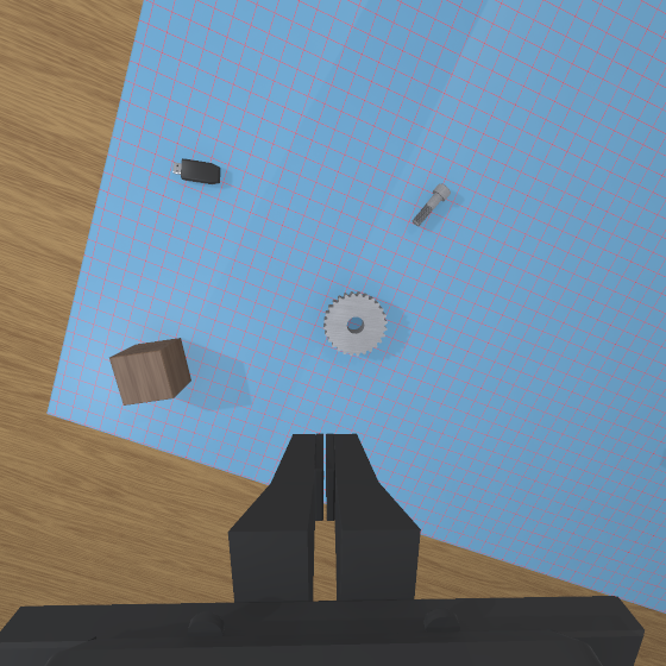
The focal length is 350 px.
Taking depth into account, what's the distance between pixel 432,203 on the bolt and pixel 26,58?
Approximately 119.4 centimeters.

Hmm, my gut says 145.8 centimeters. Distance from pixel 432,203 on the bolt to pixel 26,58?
Approximately 119.4 centimeters.

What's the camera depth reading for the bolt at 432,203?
Approximately 27.9 centimeters.

